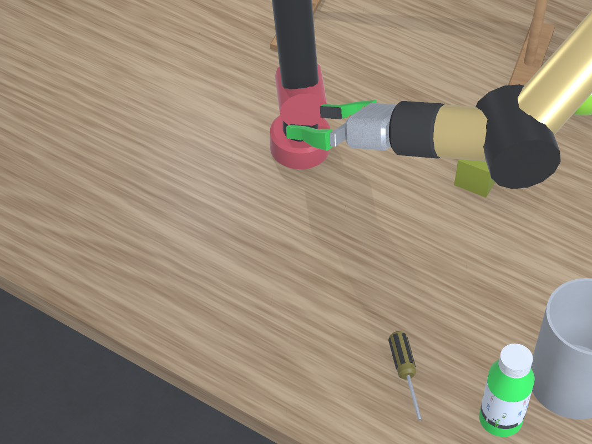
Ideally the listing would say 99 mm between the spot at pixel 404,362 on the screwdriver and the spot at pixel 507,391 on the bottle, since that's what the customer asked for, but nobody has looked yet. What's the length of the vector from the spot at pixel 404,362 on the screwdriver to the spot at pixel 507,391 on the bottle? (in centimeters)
12.8
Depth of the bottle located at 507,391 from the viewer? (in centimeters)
120
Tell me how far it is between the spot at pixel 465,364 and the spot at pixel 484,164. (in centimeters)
24.6
